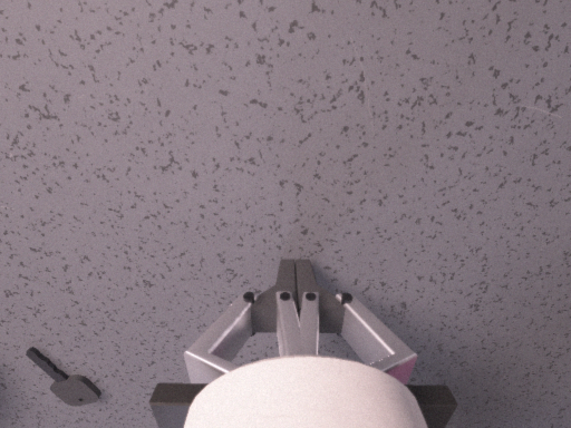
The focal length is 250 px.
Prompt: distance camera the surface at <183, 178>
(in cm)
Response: 11.6 centimetres

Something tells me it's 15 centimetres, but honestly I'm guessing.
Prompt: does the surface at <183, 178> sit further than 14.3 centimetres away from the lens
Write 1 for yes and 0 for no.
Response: 0

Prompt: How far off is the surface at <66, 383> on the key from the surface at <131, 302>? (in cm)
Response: 9 centimetres

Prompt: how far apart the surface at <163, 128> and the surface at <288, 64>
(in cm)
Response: 5.8 centimetres

